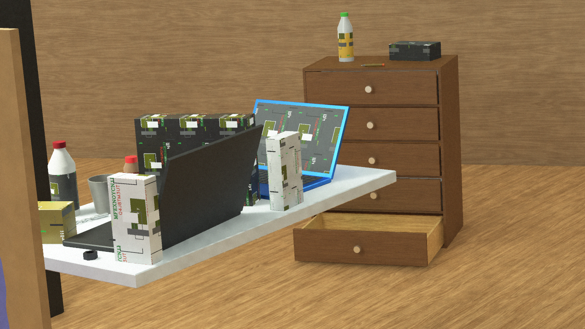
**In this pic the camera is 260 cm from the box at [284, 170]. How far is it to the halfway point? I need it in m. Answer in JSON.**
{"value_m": 1.3}

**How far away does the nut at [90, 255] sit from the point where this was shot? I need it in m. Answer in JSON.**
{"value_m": 2.35}

